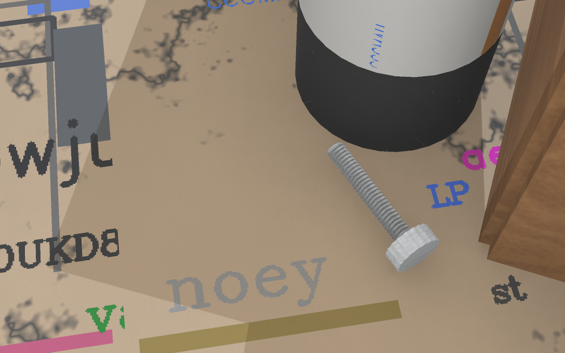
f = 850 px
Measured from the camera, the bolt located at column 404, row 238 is 233 millimetres away.
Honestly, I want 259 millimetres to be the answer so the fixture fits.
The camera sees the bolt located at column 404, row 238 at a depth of 233 millimetres.
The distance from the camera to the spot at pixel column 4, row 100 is 269 millimetres.
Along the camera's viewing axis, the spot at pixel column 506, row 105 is 270 millimetres out.
